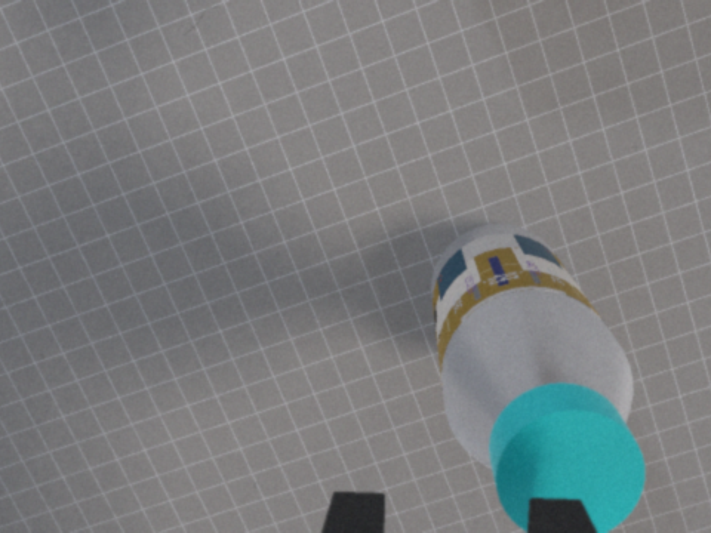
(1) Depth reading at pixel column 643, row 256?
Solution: Roughly 27.3 centimetres from the viewpoint.
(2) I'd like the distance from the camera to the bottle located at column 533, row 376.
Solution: It's 17.1 centimetres away.
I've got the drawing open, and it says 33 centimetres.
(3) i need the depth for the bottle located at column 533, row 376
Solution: Based on your figure, 33 centimetres.
